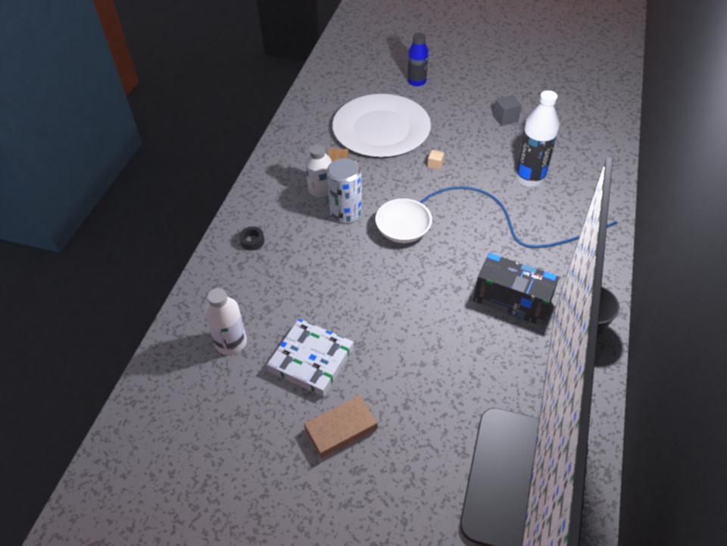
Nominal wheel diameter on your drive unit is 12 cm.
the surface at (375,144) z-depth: 153.3 cm
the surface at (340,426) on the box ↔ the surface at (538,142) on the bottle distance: 68.9 cm
